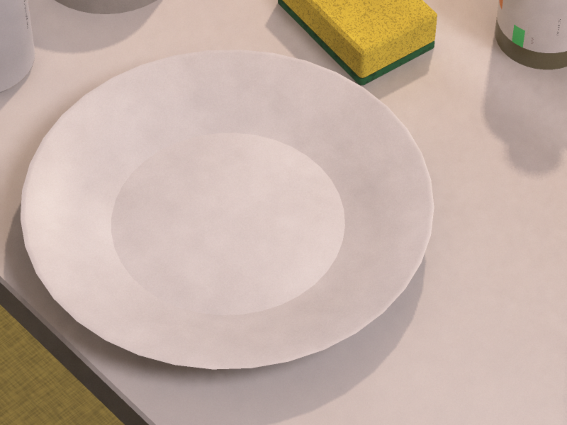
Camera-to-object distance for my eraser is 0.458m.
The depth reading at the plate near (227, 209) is 1.152m.
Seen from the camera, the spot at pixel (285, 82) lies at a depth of 1.197m.
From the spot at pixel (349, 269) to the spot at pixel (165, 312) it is 0.107m.
